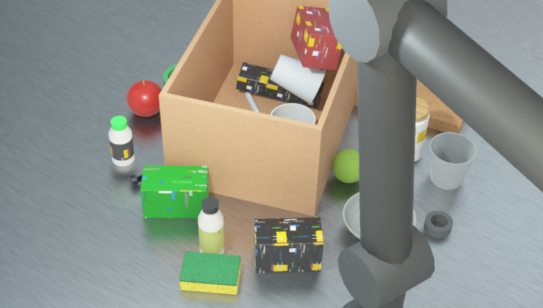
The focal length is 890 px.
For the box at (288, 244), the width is 0.12 metres.
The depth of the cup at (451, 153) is 1.77 metres.
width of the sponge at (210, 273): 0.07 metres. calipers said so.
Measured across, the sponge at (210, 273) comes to 0.07 metres.
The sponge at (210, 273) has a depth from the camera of 1.59 metres.
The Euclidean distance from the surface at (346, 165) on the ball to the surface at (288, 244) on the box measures 0.25 metres.
